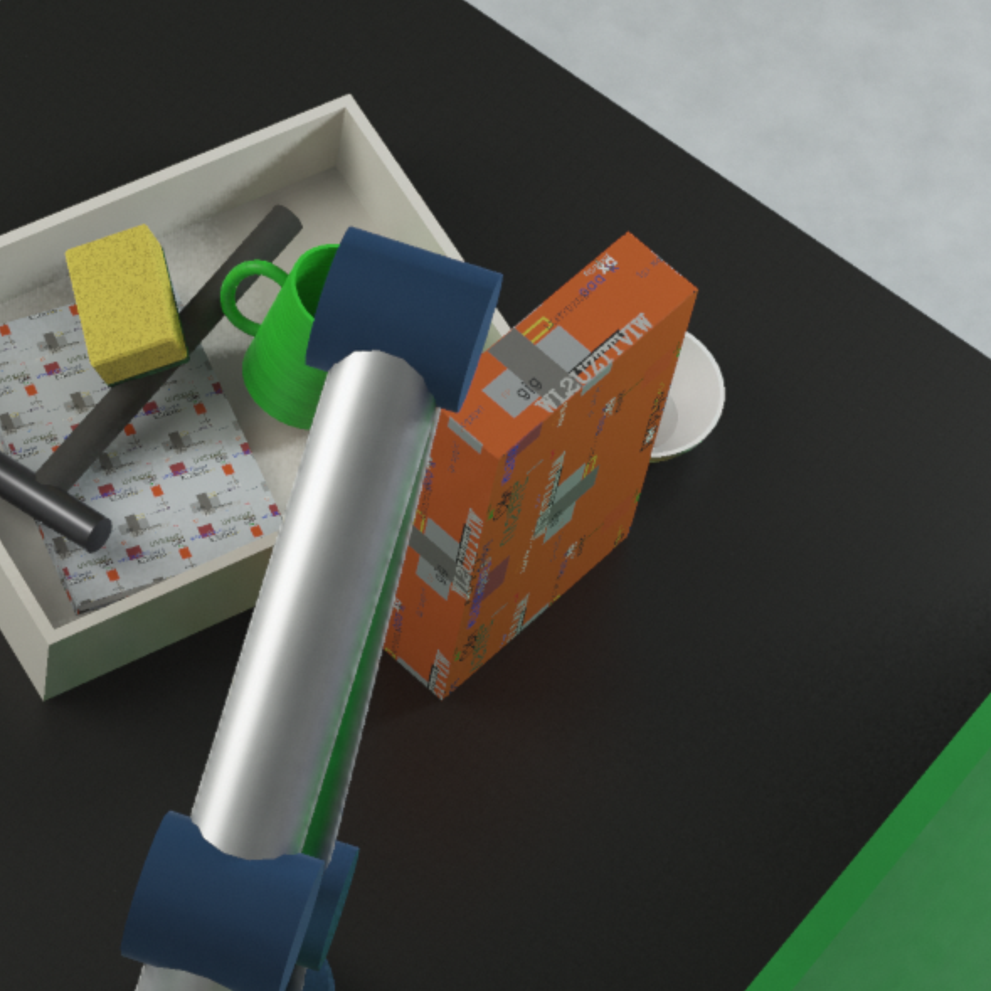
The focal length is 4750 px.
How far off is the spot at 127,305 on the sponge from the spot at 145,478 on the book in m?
Around 0.12 m.
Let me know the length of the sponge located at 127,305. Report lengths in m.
Around 0.1 m.
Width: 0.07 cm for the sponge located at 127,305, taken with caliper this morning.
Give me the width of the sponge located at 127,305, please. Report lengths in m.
That 0.07 cm doesn't fit this picture. I'd estimate 0.07 m.
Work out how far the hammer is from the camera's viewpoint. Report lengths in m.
Around 3.22 m.
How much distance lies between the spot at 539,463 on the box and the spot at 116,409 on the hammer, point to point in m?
Around 0.36 m.
